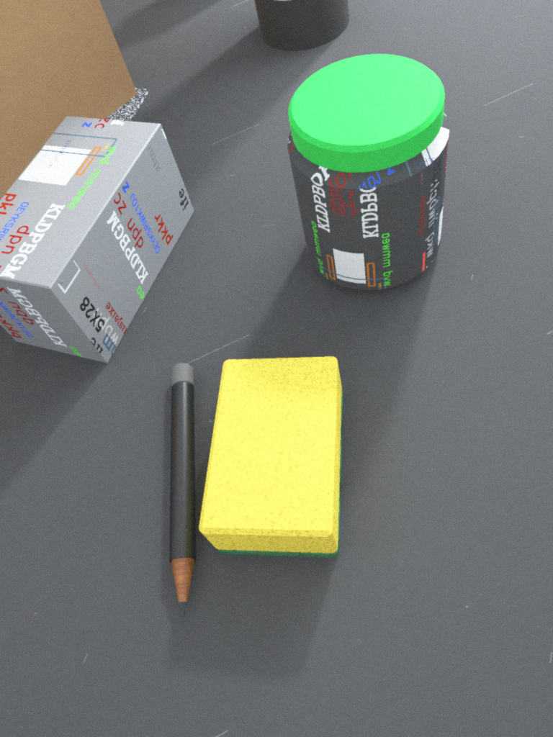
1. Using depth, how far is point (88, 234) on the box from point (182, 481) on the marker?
137mm
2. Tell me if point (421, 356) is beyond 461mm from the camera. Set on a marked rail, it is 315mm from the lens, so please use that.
no
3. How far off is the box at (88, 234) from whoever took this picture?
310mm
